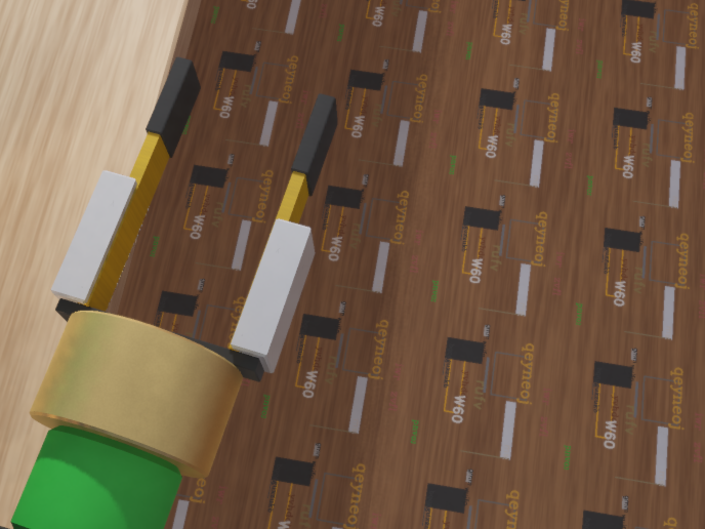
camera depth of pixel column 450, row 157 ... 159.7 centimeters
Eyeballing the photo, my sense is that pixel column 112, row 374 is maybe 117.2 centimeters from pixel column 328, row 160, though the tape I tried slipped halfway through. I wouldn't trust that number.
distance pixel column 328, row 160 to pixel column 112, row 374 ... 123.5 centimeters
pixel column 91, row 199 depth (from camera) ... 42.8 centimeters
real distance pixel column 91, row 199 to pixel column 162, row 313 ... 108.1 centimeters
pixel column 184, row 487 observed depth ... 139.4 centimeters
